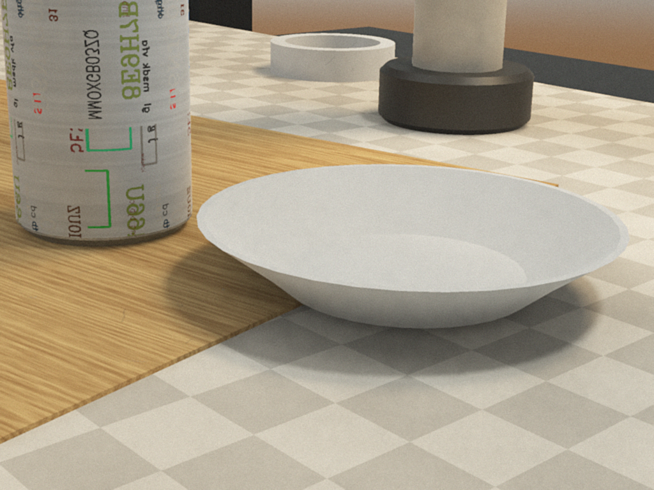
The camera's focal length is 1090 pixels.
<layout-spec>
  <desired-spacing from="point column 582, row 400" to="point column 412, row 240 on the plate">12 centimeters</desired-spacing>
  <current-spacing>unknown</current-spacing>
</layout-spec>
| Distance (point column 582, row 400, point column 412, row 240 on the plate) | 14 centimeters |
